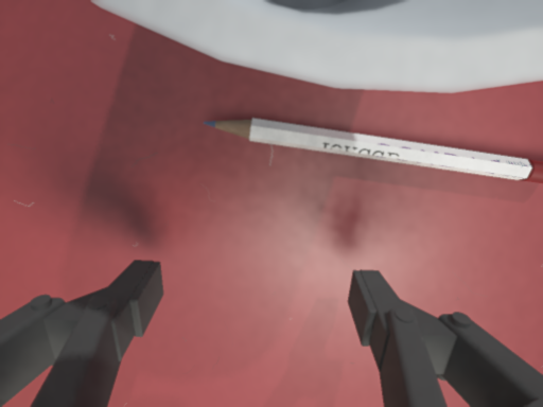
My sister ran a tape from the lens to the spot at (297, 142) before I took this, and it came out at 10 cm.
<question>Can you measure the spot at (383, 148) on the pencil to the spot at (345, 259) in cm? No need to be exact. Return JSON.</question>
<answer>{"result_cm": 5}</answer>
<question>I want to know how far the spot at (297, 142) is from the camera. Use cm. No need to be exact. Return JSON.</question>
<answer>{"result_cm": 10}</answer>
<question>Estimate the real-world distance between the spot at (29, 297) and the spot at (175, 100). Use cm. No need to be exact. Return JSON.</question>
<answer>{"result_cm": 11}</answer>
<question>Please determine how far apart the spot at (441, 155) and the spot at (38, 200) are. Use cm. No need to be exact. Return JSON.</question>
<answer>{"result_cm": 14}</answer>
